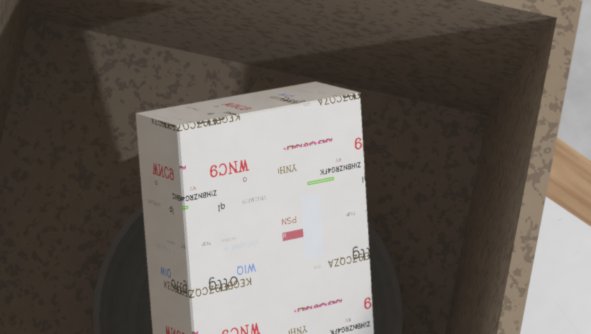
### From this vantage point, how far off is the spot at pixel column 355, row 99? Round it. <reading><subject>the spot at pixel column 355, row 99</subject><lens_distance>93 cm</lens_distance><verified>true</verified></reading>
93 cm

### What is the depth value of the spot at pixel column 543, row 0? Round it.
around 94 cm

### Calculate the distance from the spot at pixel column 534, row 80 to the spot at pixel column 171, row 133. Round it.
around 15 cm

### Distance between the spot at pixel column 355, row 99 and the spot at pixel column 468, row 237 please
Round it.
around 17 cm

